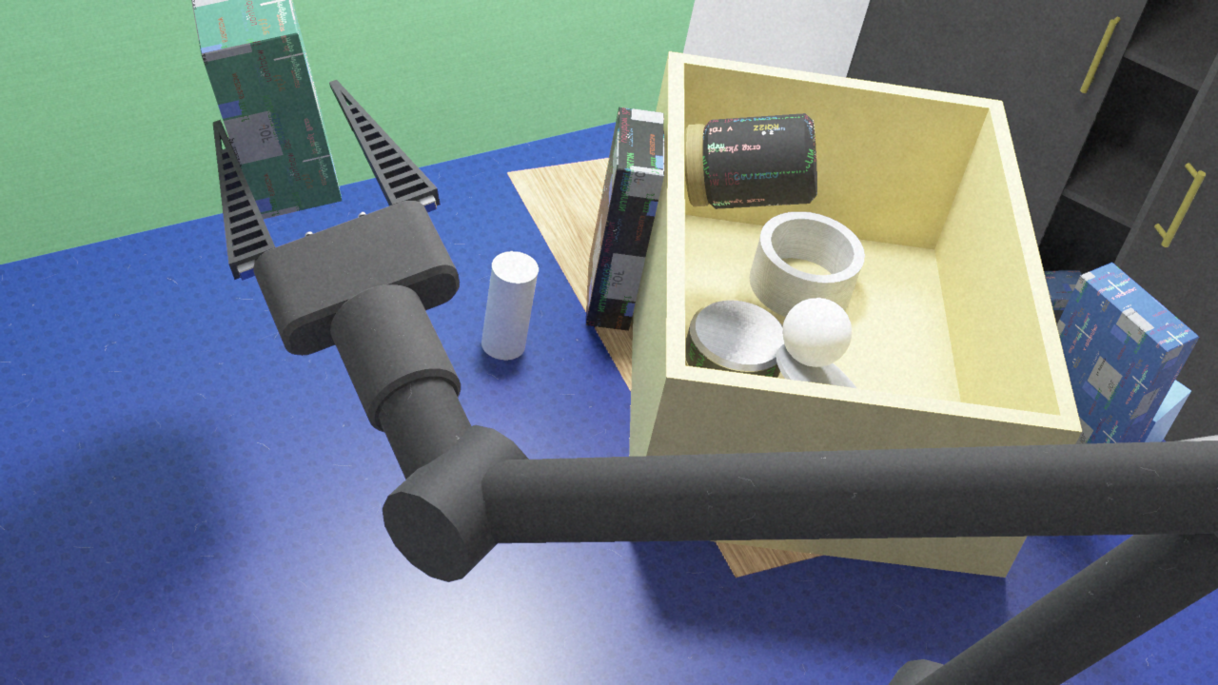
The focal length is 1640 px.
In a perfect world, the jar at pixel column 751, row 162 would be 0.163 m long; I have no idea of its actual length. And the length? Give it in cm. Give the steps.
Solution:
Distance from the camera ≈ 131.4 cm
Endpoints: (684, 165), (815, 158)
Span in the image = √((815 − 684)² + (165 − 158)²) = 131 px
Real span = distance from the camera × span in the image ÷ focal length = 131.4 × 131 ÷ 1640 = 10.5 cm
